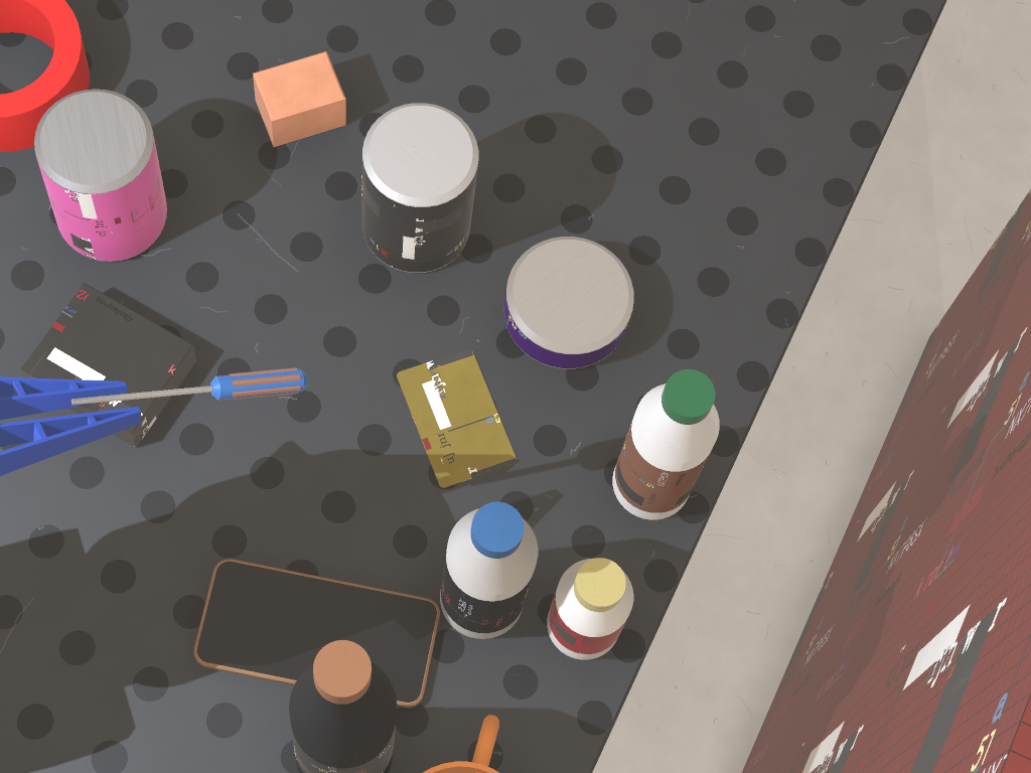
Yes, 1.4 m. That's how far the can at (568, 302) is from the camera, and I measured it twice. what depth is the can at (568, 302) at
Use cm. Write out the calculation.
Depth ≈ 140.0 cm (as stated)
Answer: 140.0 cm
